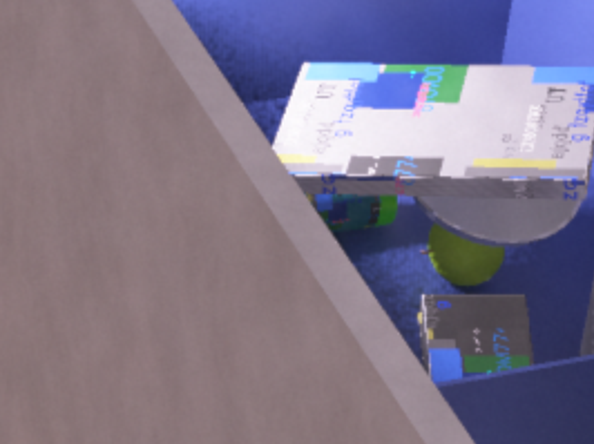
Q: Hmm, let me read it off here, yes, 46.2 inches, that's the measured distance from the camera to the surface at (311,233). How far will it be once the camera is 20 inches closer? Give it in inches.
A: 26.2 inches
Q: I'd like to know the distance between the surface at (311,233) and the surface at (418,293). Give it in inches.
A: 32.1 inches
